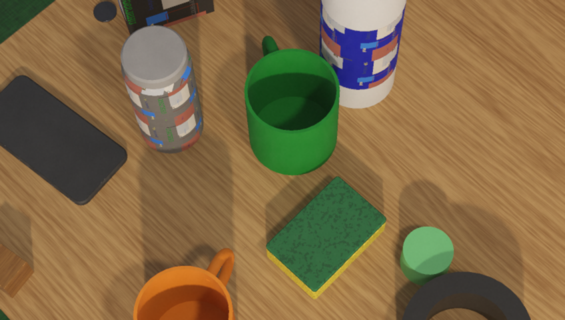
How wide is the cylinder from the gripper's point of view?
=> 51 mm
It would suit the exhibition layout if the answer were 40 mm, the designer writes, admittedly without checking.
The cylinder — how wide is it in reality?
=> 51 mm
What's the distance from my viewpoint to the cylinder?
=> 992 mm
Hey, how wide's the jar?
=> 60 mm
